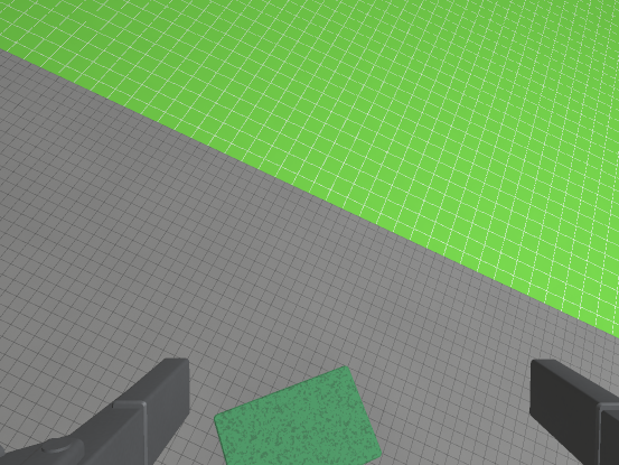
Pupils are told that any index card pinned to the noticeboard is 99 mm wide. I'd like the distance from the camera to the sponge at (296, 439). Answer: 319 mm
